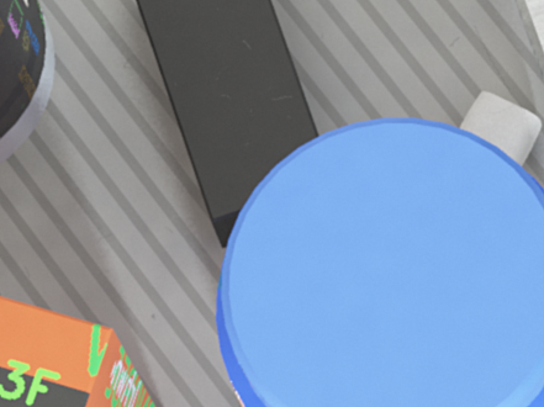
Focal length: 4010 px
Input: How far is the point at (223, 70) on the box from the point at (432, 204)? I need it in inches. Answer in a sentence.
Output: The direct distance between the point at (223, 70) on the box and the point at (432, 204) works out to 5.7 in.
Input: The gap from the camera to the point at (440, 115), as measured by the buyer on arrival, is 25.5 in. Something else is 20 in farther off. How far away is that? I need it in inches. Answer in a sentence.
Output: That would be 45.5 in.
